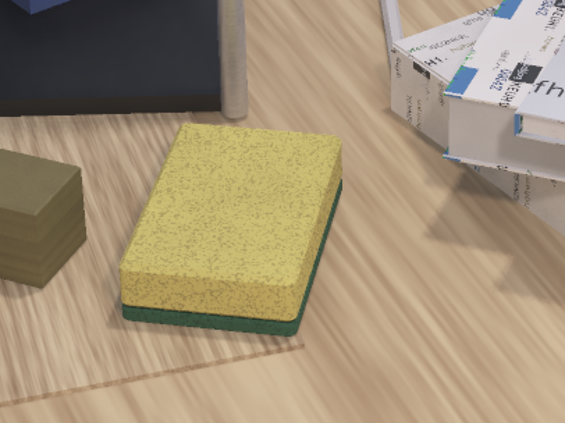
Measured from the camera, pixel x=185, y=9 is 1021mm away.
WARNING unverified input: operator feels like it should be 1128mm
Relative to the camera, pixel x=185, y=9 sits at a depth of 1021mm.
